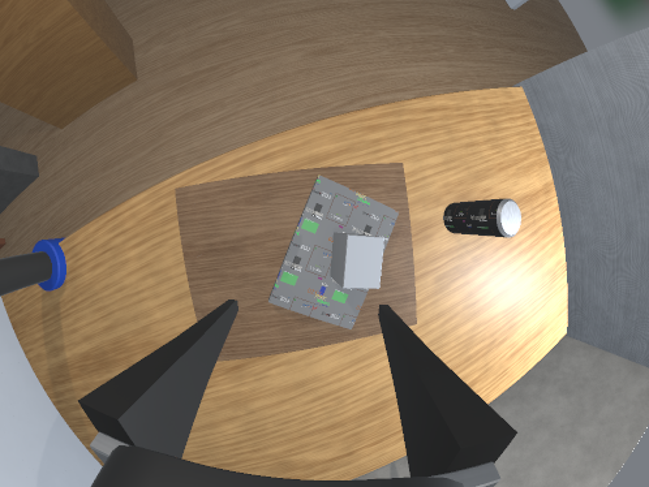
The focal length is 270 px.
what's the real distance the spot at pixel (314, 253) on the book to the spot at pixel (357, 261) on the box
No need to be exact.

Close to 8 cm.

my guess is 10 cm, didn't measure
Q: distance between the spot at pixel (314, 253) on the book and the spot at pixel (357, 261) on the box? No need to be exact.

They're about 8 cm apart.

